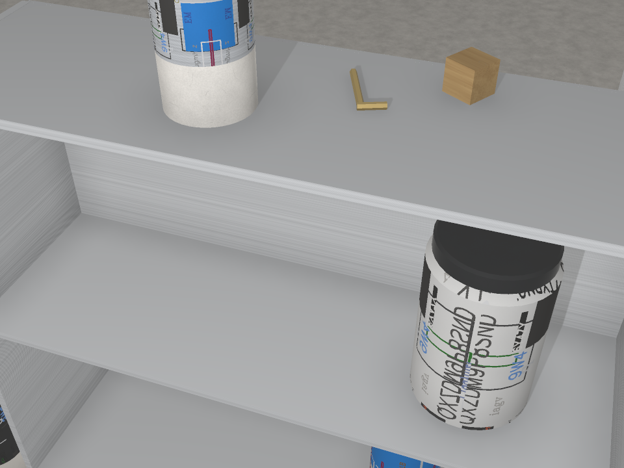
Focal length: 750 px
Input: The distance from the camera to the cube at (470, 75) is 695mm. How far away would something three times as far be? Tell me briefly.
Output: That comes to 2085mm.
